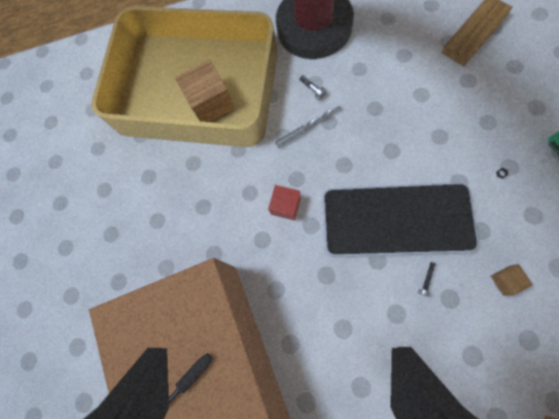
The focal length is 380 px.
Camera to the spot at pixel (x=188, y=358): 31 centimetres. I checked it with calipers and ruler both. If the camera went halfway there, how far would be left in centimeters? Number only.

15.5

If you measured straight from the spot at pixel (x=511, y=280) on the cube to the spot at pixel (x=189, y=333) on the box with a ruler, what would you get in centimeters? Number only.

30.3

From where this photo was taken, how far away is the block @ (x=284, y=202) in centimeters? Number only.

40.3

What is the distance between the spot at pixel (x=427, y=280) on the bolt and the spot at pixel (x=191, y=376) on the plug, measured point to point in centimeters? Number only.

24.4

